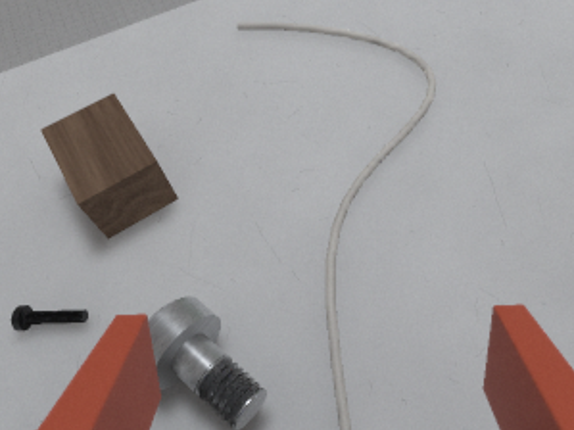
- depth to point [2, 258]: 231 millimetres
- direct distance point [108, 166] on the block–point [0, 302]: 71 millimetres
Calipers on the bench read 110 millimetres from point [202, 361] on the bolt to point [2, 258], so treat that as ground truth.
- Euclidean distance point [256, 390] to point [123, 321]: 80 millimetres
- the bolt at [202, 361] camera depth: 170 millimetres
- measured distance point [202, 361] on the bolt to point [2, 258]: 110 millimetres
